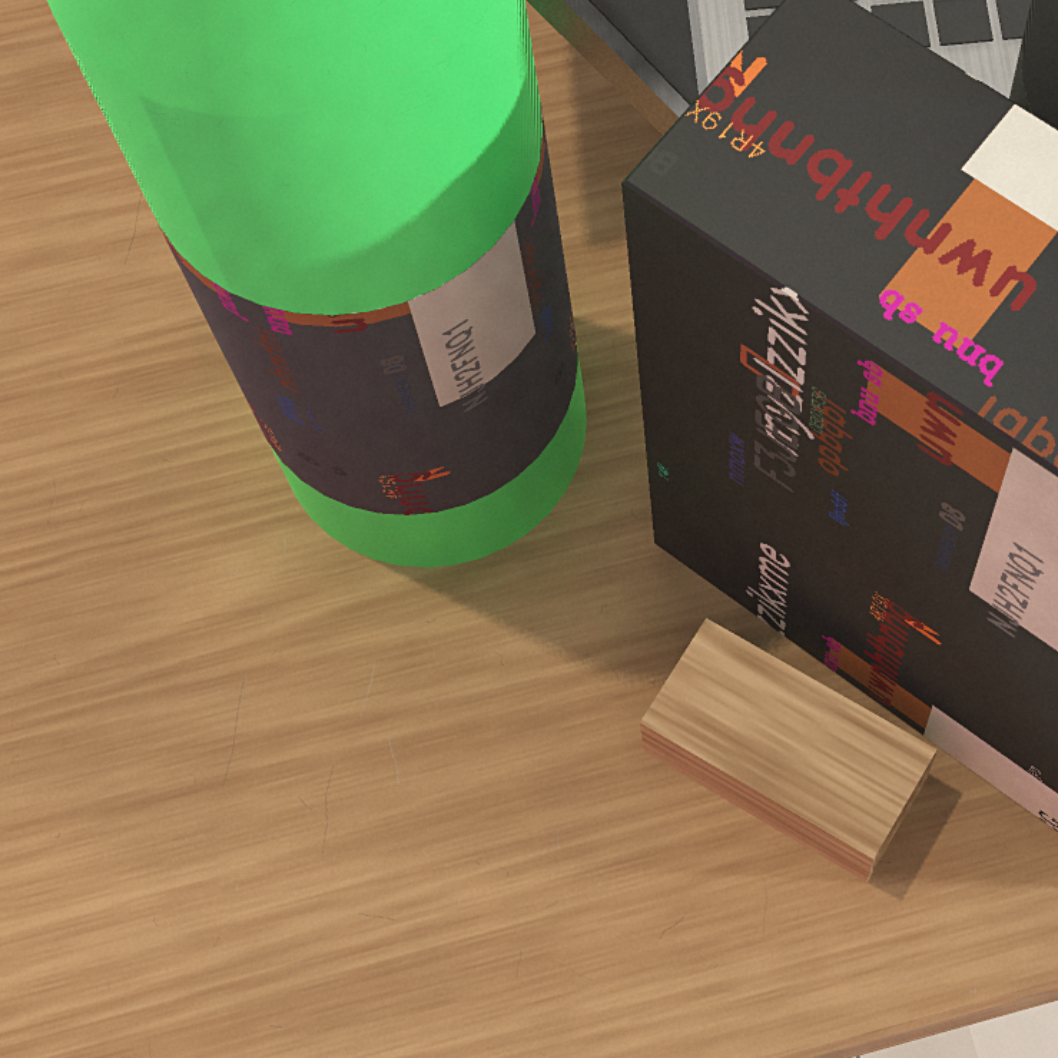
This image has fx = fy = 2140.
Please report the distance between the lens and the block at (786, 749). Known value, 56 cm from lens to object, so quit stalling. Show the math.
Distance from the camera = 56.0 cm (as stated)
Answer: 56.0 cm
